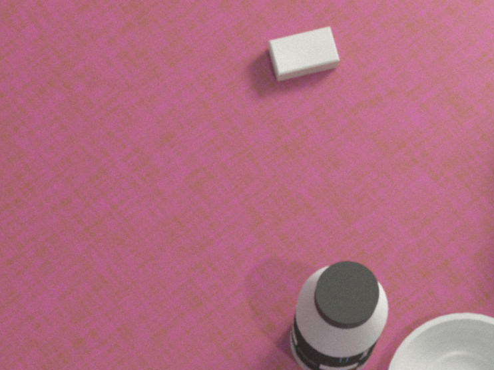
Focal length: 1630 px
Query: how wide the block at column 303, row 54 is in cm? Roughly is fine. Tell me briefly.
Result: About 2 cm.
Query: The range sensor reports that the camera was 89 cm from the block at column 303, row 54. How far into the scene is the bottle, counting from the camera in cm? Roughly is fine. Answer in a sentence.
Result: That's 75 cm.
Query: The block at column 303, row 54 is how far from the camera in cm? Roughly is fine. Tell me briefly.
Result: Using the given value, 89 cm.
